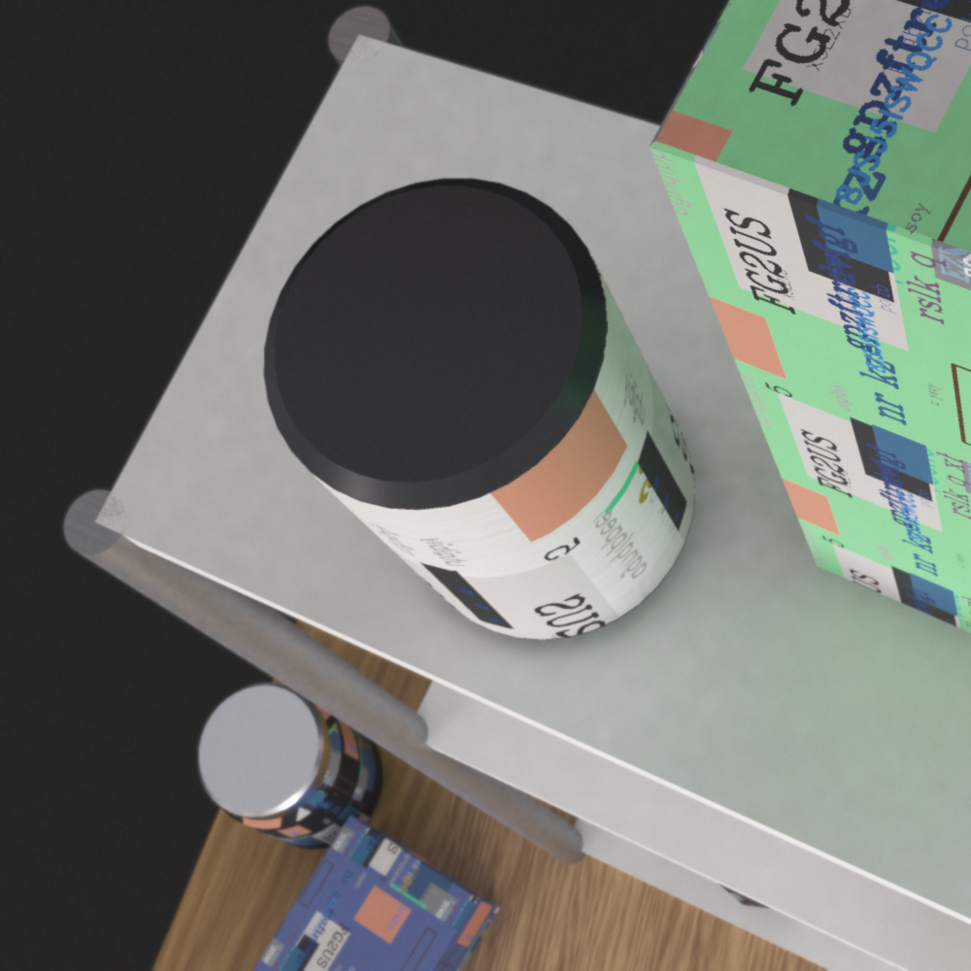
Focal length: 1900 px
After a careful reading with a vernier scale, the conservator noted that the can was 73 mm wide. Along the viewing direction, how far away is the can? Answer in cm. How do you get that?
True size ≈ 7.3 cm (from the question)
Edges: (332, 492), (634, 338)
Size in pixels = √((634 - 332)² + (492 - 338)²) = 339 px
Depth = focal length × true size / size in pixels = 1900 × 7.3 / 339 = 40.9 cm
